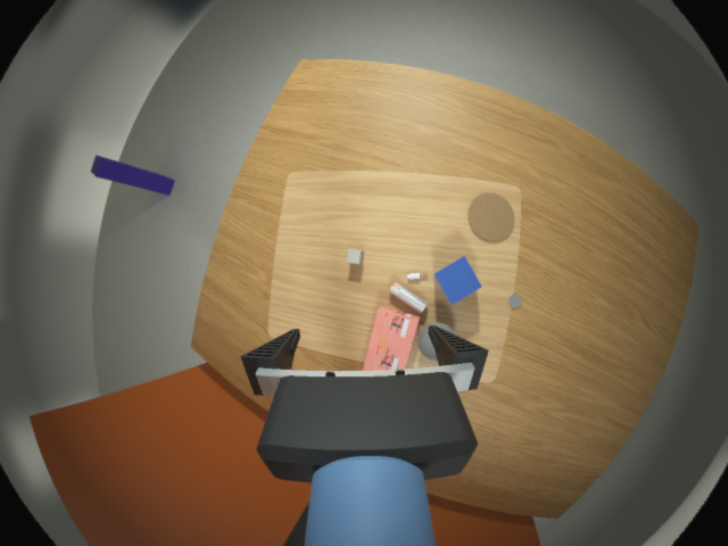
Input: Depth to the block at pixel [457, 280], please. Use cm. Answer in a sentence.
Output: The range from the camera to the block at pixel [457, 280] is 38 cm.
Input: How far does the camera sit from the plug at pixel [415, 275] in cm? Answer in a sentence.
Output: Measured from the camera, the plug at pixel [415, 275] is 44 cm away.
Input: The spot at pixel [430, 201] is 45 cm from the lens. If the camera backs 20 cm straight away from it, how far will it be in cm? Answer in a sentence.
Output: Going by the figure you gave, it's 65 cm.
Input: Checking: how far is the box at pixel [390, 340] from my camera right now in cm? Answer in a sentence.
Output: The box at pixel [390, 340] sits 43 cm from the camera.
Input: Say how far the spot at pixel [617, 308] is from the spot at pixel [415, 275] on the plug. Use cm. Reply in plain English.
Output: Straight-line distance, the spot at pixel [415, 275] on the plug to the spot at pixel [617, 308]: 45 cm.
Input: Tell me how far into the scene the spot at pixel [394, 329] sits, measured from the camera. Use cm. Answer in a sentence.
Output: The spot at pixel [394, 329] sits 43 cm from the camera.
